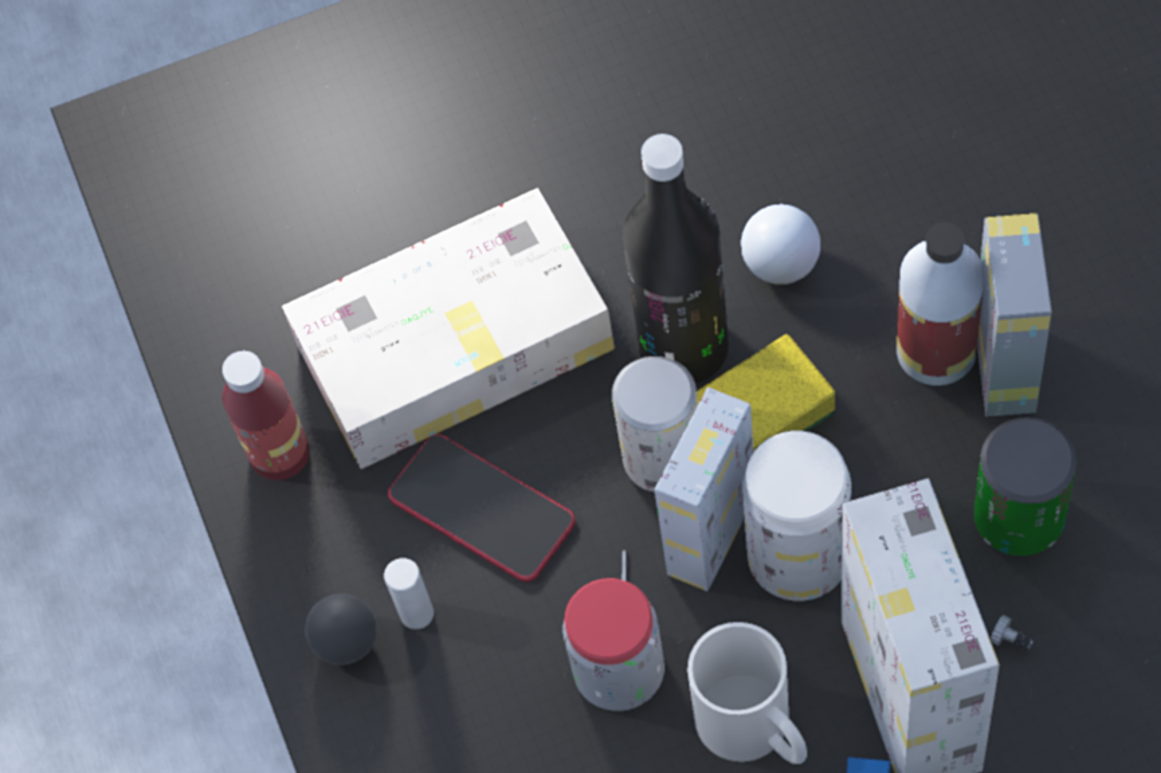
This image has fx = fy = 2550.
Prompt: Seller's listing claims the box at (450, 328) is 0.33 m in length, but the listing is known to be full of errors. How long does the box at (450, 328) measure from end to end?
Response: Roughly 0.24 m.

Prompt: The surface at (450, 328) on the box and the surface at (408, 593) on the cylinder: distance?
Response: Roughly 0.24 m.

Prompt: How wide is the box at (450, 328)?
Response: Roughly 0.15 m.

